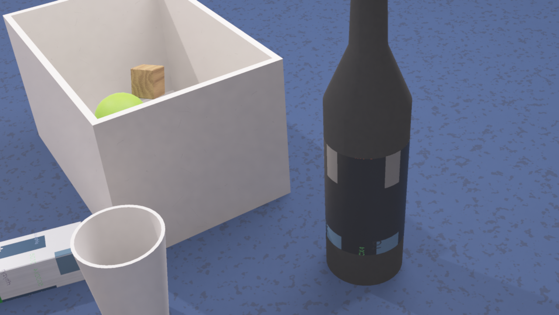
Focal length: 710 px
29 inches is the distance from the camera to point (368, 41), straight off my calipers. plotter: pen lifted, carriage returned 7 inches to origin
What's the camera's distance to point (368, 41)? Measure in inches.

The stated value is 29 inches.

